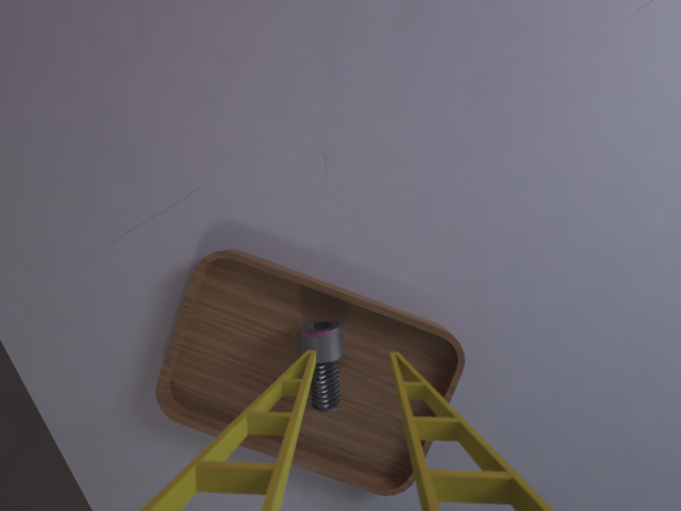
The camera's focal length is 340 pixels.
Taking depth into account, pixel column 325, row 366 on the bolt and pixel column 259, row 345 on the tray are 5 centimeters apart.
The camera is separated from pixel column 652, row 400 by 24 centimeters.
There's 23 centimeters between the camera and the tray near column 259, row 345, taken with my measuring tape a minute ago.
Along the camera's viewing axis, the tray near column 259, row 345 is 23 centimeters out.
